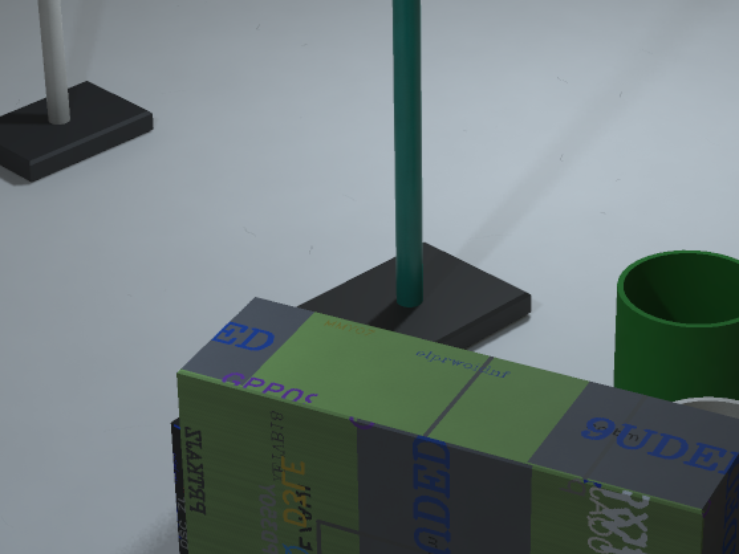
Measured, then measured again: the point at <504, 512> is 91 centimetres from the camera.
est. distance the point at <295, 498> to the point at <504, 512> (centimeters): 8.8
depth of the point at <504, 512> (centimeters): 91
